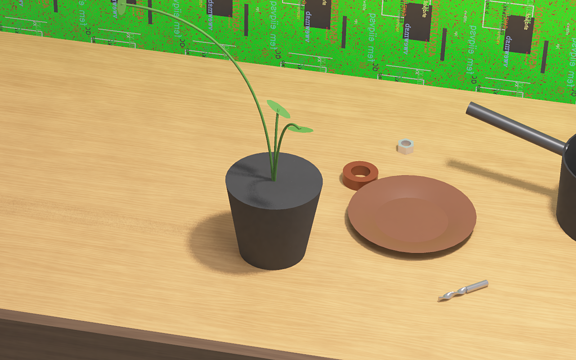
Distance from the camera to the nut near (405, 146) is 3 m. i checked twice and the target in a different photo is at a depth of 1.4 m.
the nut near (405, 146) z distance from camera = 3 m
